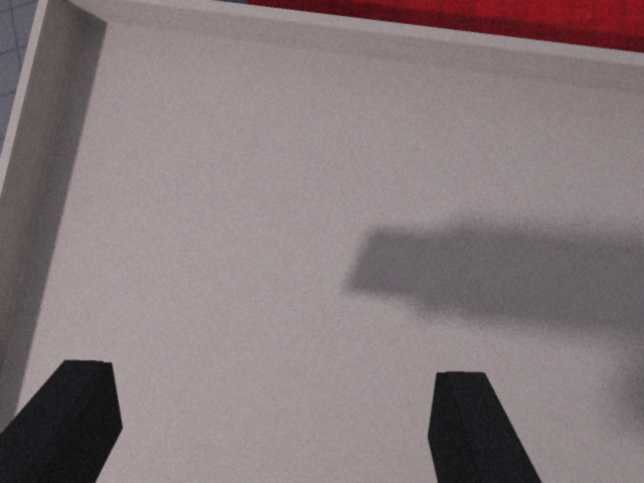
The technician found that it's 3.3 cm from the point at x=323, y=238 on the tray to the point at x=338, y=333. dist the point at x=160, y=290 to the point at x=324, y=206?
~6.7 cm
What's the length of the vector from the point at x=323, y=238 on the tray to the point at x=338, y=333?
3.3 cm
